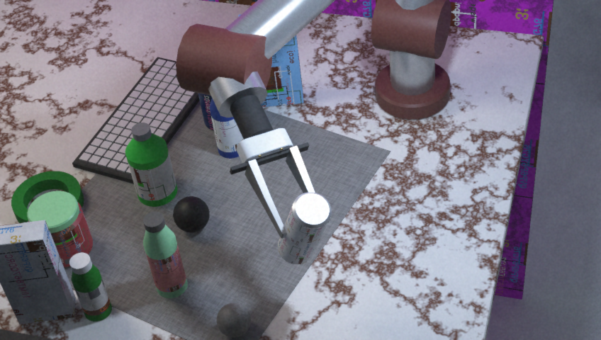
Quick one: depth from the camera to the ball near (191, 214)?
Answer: 1.65 metres
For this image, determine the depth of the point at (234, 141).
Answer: 1.77 metres
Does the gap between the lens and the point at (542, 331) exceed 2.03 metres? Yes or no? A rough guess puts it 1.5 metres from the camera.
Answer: yes
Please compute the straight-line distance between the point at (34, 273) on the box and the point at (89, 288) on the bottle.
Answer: 0.08 metres
